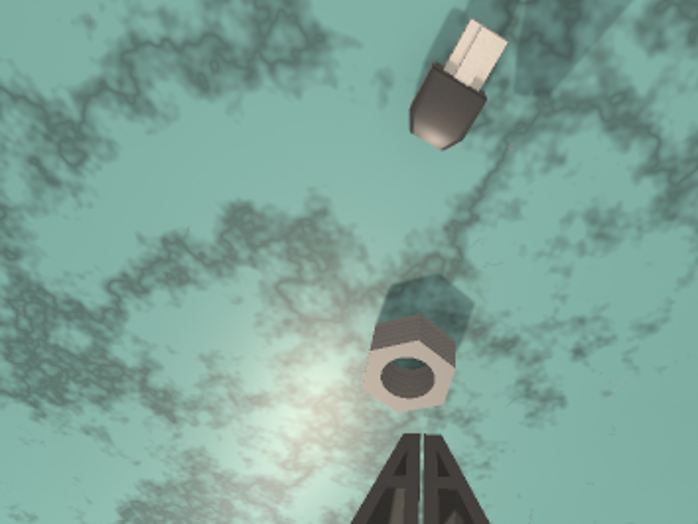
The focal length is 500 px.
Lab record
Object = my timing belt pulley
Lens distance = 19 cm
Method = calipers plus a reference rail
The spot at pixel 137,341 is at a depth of 22.1 cm.
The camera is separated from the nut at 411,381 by 19.8 cm.
